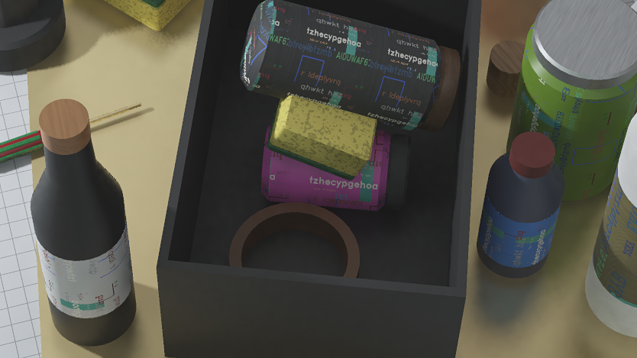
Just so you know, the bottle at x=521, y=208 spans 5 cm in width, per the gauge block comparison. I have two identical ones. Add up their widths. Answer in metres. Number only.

0.1

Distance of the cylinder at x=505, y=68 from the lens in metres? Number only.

1.284

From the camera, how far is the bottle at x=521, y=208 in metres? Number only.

1.142

